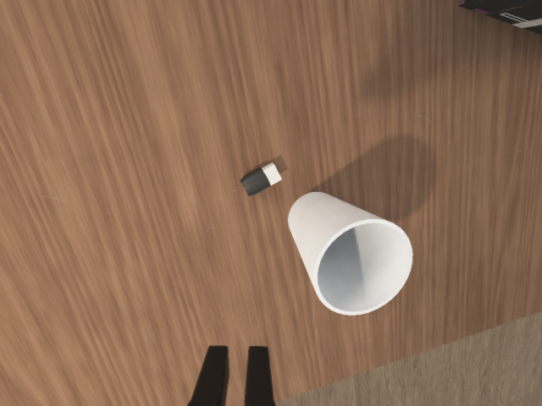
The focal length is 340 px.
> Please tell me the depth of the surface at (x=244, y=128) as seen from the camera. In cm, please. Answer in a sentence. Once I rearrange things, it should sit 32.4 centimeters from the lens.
Seen from the camera, the surface at (x=244, y=128) lies at a depth of 30.4 centimeters.
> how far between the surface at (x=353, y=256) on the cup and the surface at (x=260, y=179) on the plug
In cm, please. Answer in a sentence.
Measured in 3D, the distance from the surface at (x=353, y=256) on the cup to the surface at (x=260, y=179) on the plug is 11.3 centimeters.
